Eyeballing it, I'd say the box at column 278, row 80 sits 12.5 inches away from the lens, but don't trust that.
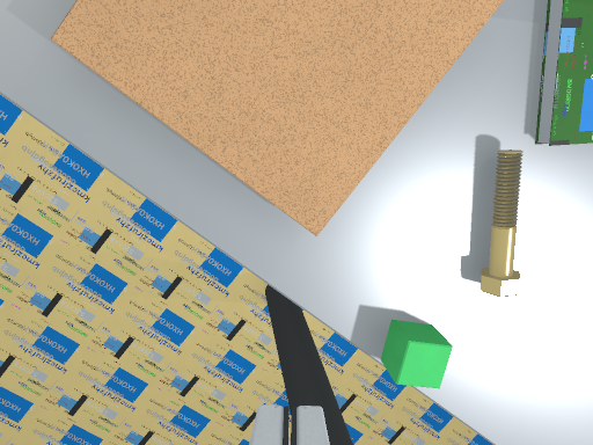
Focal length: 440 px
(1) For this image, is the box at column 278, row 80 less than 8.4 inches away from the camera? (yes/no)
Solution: no
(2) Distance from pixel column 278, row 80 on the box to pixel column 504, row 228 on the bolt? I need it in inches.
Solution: It's about 8.8 inches.
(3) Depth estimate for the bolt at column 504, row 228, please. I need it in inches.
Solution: It's roughly 14.4 inches from the lens.
